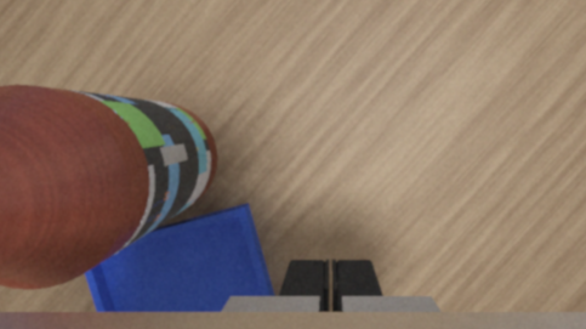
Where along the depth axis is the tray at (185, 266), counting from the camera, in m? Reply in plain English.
Around 0.246 m.
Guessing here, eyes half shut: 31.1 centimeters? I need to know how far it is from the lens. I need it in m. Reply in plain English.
I'd estimate 0.246 m.
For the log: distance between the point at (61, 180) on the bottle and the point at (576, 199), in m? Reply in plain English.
My estimate is 0.262 m.
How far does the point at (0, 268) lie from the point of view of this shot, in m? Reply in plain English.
The point at (0, 268) sits about 0.115 m away.
